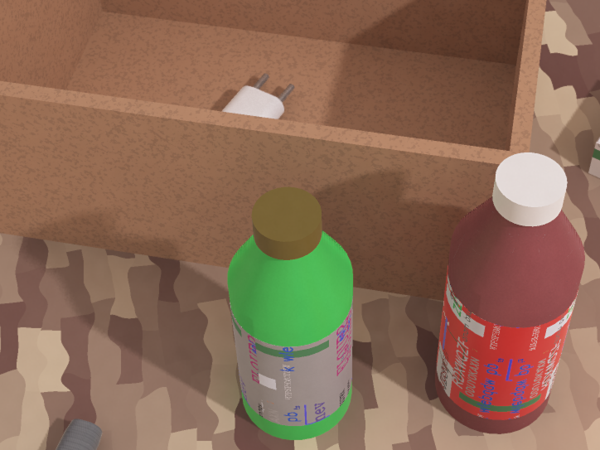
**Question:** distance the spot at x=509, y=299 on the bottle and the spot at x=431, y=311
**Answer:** Just about 14.1 cm.

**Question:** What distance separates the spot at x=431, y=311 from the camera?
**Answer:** Roughly 65.3 cm from the viewpoint.

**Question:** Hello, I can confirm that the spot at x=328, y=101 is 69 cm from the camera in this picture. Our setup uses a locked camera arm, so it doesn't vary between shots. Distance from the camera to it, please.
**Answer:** It's 69 cm away.

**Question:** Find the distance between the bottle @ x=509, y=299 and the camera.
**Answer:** The depth is 47.3 cm.

